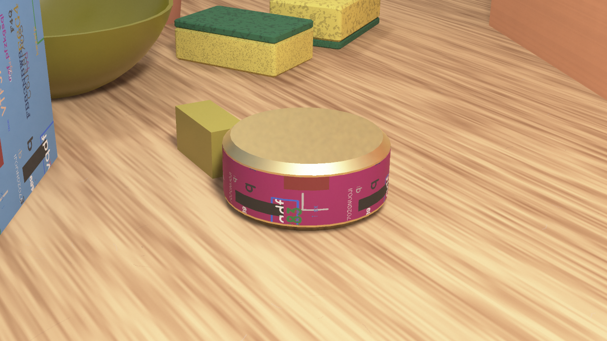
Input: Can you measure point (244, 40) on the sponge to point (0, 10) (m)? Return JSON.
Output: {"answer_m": 0.253}
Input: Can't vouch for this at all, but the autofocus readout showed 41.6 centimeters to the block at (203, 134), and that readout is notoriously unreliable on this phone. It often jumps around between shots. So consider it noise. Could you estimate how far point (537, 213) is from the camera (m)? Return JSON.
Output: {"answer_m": 0.415}
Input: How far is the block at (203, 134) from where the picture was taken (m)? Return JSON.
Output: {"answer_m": 0.445}
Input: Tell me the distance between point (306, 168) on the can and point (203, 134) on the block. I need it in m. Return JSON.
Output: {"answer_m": 0.088}
